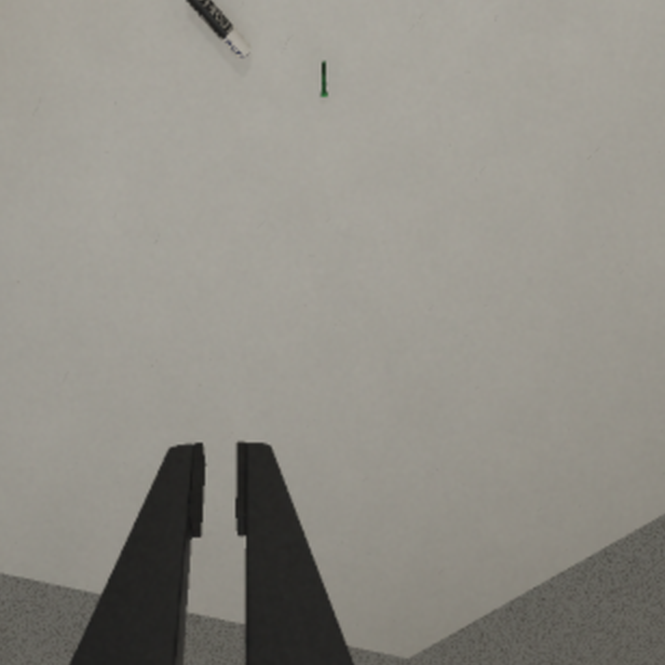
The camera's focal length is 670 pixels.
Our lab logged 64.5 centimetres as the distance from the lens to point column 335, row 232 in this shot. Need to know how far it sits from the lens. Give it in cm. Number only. 64.5
